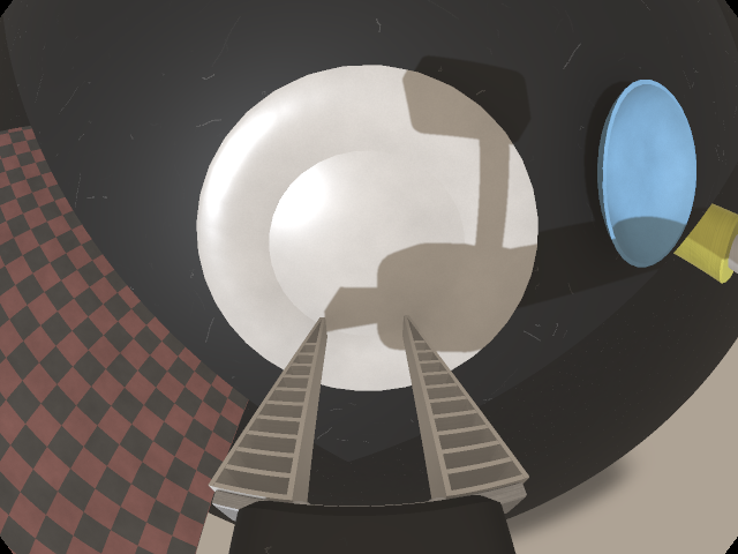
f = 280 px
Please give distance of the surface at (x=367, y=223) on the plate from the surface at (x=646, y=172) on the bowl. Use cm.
~20.5 centimetres
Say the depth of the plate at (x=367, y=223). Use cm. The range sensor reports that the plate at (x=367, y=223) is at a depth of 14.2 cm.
14.2 centimetres
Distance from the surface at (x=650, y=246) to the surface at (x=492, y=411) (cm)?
~145.4 centimetres
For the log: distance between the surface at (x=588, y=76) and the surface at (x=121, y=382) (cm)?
~69.5 centimetres
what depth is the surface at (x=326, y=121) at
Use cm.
~11.4 centimetres
